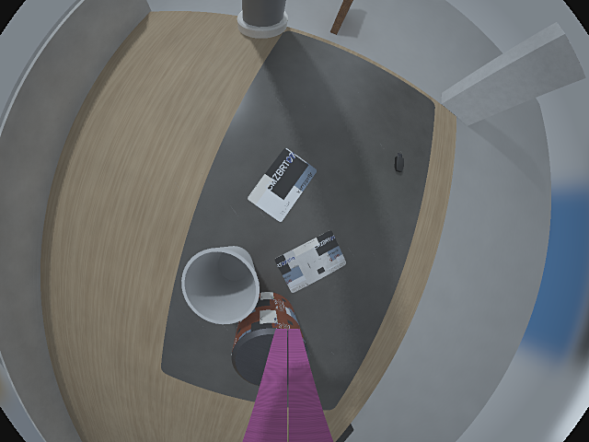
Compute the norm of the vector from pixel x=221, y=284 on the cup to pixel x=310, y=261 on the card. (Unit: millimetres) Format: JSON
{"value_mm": 119}
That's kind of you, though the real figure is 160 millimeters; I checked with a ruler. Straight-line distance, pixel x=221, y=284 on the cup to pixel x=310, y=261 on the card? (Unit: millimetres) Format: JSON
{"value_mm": 160}
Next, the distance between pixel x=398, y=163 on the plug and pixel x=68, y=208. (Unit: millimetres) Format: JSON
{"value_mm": 750}
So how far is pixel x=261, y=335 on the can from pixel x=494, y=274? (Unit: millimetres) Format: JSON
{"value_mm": 3449}
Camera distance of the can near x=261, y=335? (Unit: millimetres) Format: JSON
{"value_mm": 224}
